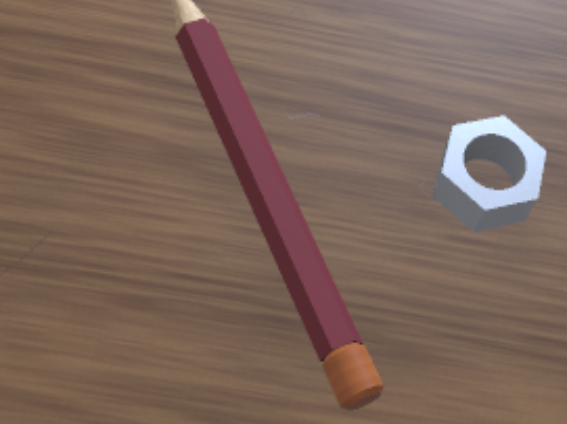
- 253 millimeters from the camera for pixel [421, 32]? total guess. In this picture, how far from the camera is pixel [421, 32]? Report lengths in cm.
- 21.4 cm from the camera.
